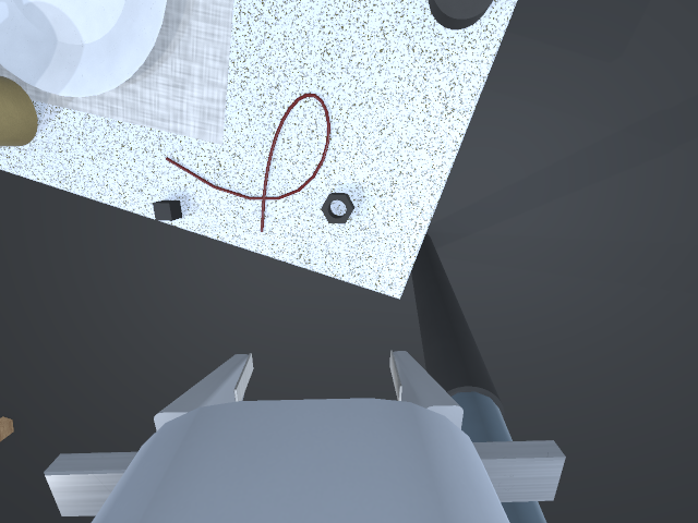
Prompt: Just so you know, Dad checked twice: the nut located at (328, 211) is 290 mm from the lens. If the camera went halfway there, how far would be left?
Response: It works out to 145 mm.

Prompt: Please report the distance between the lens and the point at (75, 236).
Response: 1083 mm from the camera.

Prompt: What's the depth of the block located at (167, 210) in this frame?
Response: The camera is 303 mm from the block located at (167, 210).

